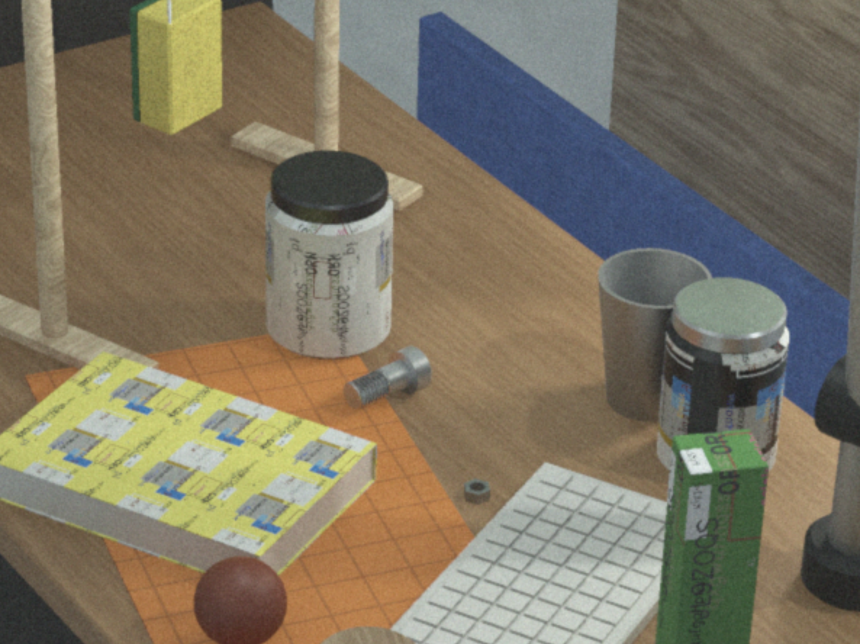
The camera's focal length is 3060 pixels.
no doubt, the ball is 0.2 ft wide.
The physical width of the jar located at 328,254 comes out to 0.3 ft.
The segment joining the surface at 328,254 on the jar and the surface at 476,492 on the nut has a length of 0.8 ft.
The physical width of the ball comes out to 0.2 ft.
